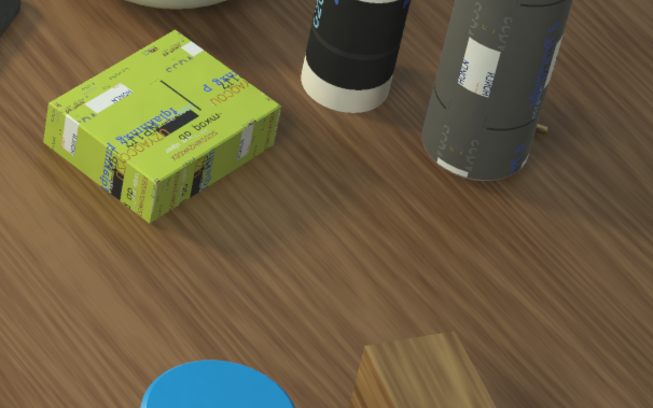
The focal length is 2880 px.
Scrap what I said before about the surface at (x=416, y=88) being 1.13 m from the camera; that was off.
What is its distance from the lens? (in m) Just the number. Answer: 1.44
